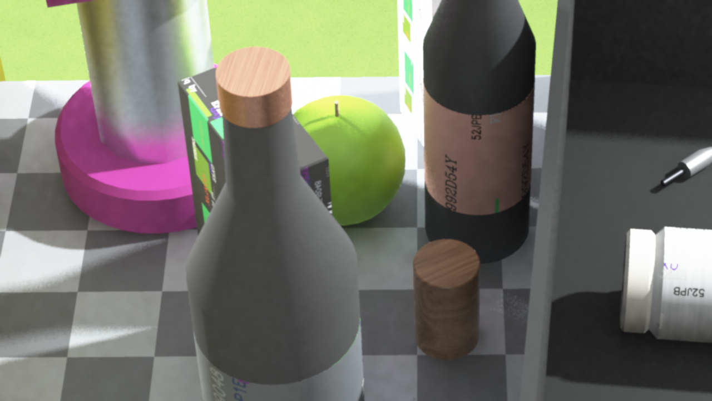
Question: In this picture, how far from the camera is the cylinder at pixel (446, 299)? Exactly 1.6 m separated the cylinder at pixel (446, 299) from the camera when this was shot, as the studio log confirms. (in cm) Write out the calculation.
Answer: Depth ≈ 160.0 cm, as given
Answer: 160.0 cm
